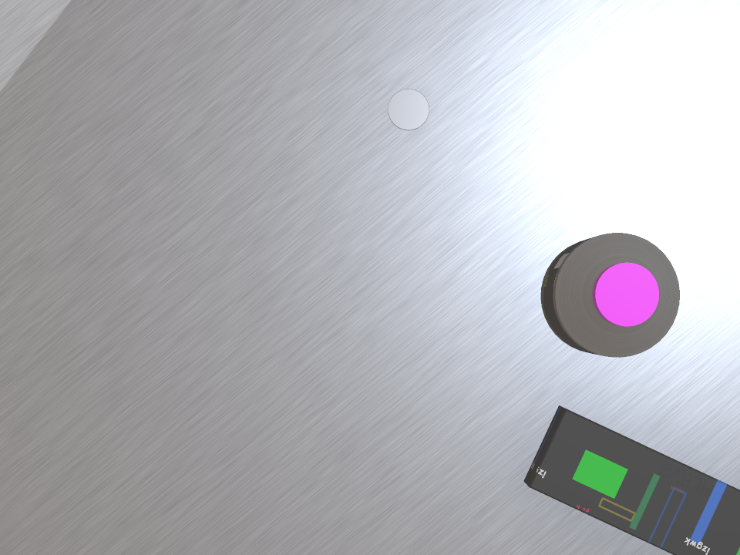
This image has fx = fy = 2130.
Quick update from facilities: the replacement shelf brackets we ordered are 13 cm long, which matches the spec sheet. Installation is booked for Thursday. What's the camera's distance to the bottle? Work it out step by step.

True span: about 5.9 cm
Endpoints: (610, 233), (610, 356)
Span in pixels = 356 - 233 = 123 px
Distance = focal length * true span / span in pixels = 2130 * 5.9 / 123 = 102.2 cm
